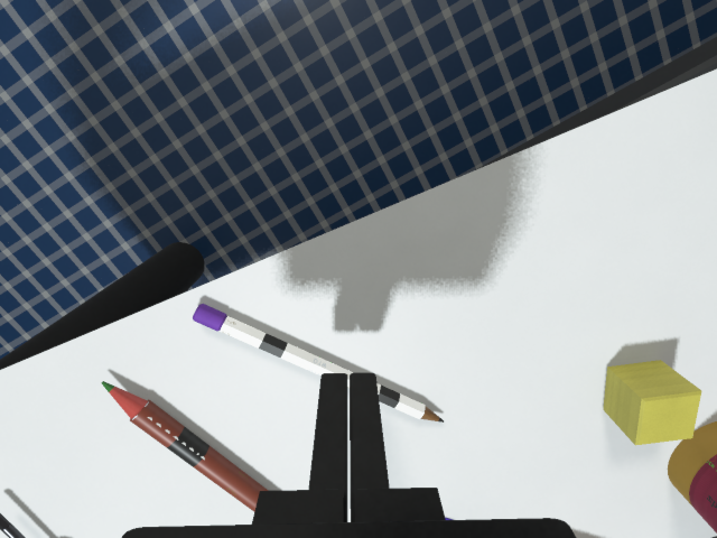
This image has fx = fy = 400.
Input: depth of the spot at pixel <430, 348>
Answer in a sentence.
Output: The distance from the camera to the spot at pixel <430, 348> is 19 cm.
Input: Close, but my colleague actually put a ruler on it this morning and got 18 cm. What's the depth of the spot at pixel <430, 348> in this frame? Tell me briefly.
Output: The spot at pixel <430, 348> sits 18 cm from the camera.
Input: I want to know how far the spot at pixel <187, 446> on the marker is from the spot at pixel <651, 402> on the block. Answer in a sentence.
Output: The spot at pixel <187, 446> on the marker and the spot at pixel <651, 402> on the block are 20.2 cm apart.
